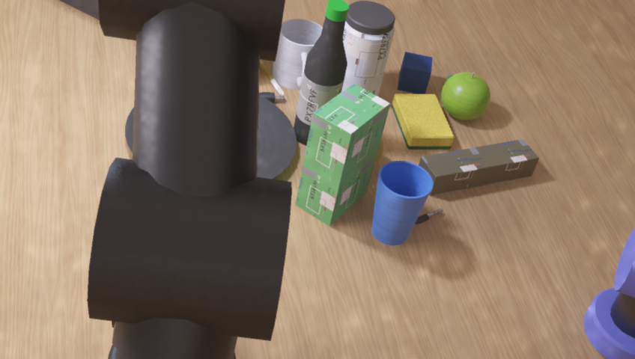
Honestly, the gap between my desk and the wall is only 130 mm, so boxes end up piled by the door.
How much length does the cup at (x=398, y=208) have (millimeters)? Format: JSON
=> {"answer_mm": 114}
